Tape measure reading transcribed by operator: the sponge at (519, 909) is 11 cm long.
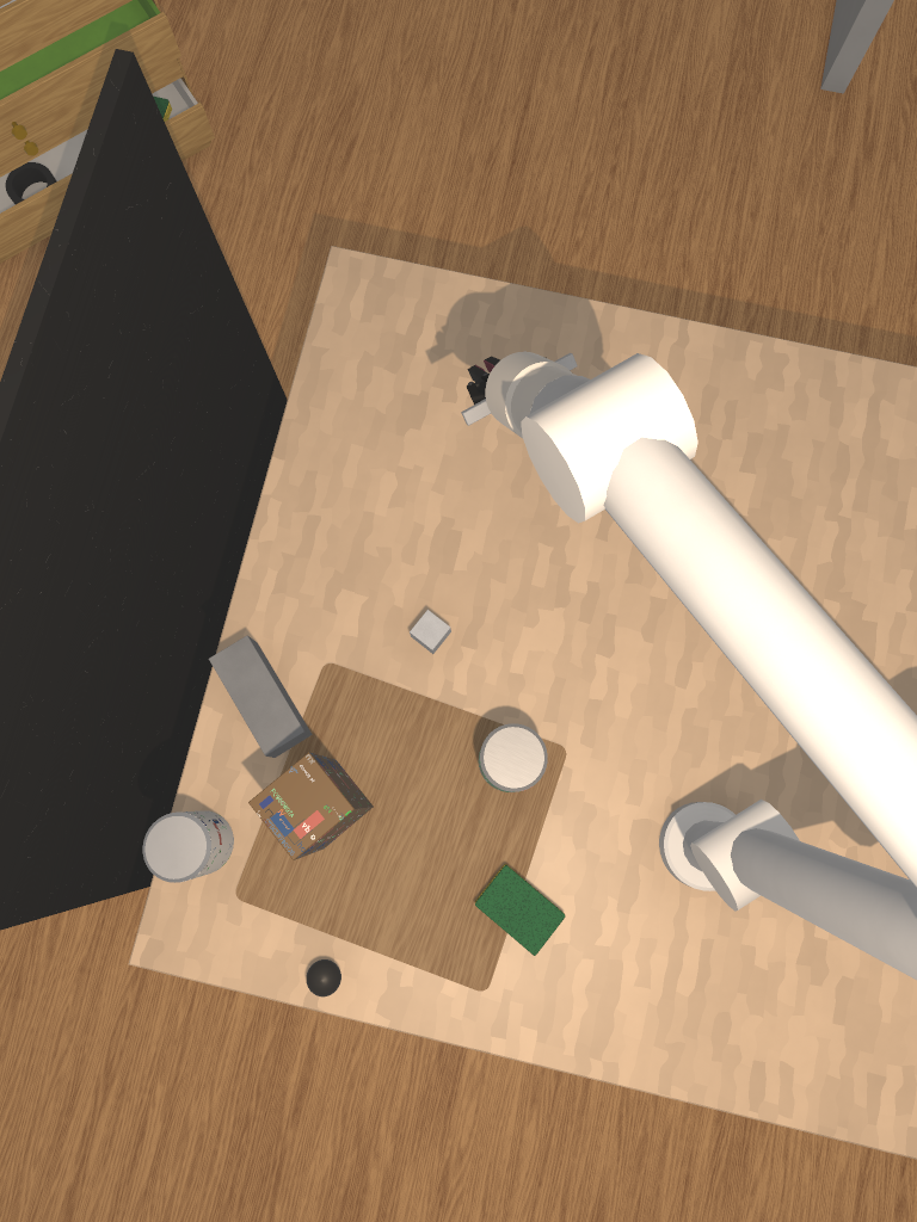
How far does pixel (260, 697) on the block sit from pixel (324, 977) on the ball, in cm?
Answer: 39 cm.
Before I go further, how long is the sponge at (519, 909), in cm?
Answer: 11 cm.
